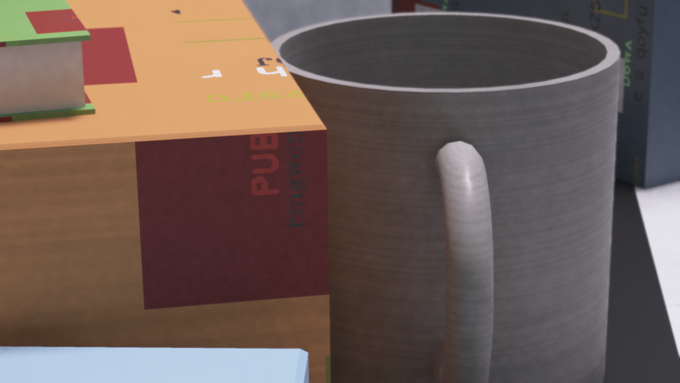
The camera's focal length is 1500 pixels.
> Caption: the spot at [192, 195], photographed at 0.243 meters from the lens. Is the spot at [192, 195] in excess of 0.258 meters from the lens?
no
